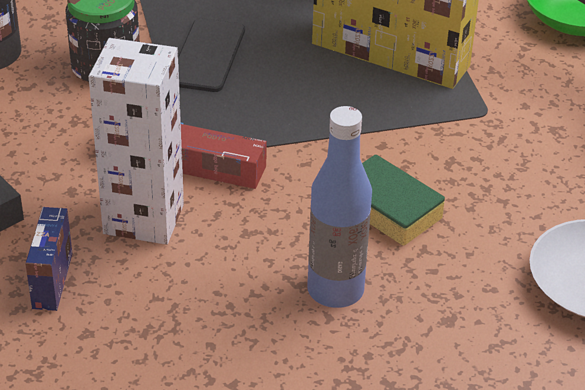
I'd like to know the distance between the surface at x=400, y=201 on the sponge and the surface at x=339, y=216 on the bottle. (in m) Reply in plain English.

It's about 0.2 meters.

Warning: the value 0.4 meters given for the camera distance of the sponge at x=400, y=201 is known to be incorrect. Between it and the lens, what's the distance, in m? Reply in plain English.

1.5 meters or so.

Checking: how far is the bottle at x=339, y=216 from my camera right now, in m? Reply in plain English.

Around 1.4 meters.

